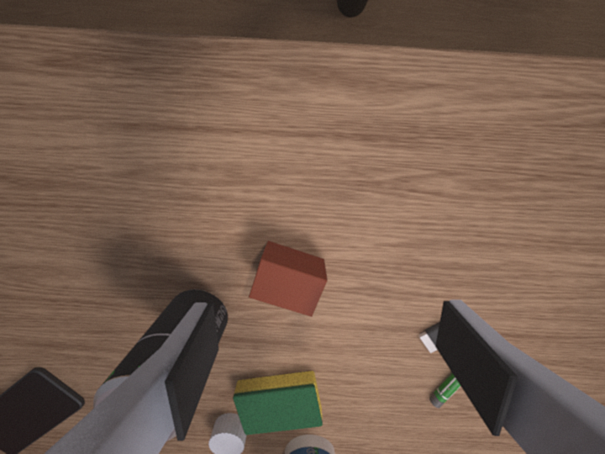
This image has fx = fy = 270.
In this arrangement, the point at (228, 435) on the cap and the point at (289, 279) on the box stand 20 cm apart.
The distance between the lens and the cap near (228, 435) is 27 cm.
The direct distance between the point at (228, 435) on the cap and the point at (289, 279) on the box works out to 20 cm.
